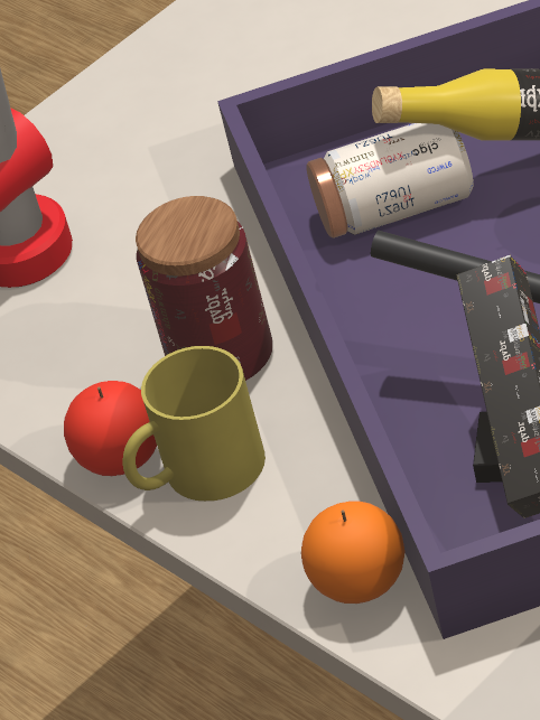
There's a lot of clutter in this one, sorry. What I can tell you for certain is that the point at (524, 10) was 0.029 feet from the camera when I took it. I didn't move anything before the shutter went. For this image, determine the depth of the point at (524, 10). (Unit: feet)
Roughly 7.9 feet. The 0.029 feet figure must have the wrong number or unit.
